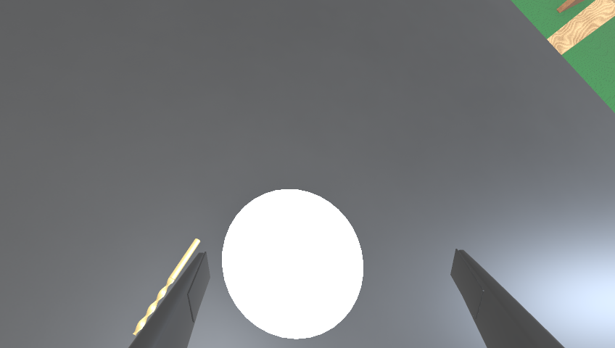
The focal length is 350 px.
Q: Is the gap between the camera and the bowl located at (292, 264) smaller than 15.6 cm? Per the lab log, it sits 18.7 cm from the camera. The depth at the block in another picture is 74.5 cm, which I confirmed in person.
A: nope
